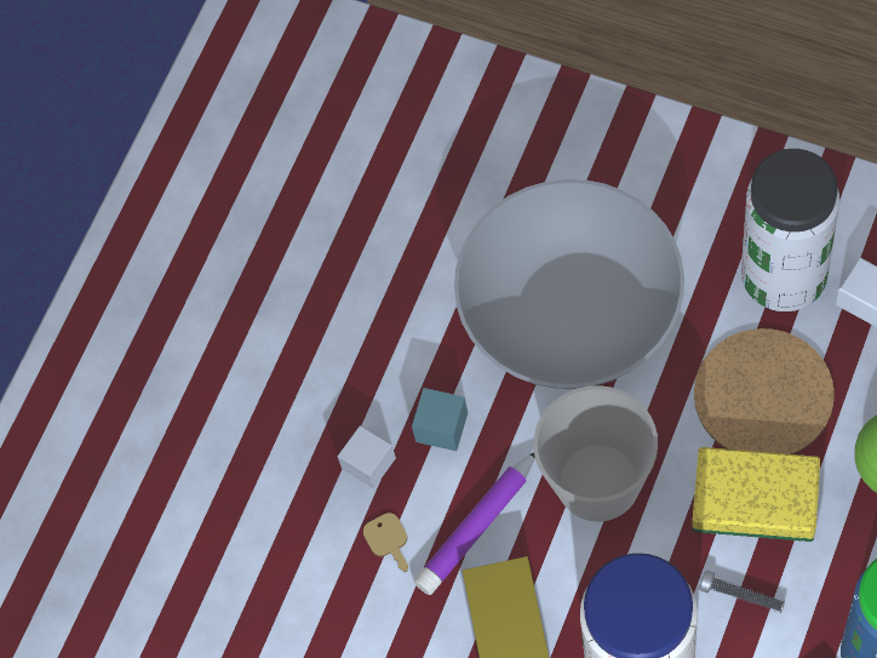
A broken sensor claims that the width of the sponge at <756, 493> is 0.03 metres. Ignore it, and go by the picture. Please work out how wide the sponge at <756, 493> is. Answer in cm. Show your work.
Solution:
Depth: about 164.8 cm
Edge pixels: (753, 535), (760, 452)
Size in the image = sqrt((760 - 753)^2 + (535 - 452)^2) = 83 px
Focal length: about 2270 px
Actual size = depth * size in the image / focal length = 164.8 * 83 / 2270 = 6.0 cm
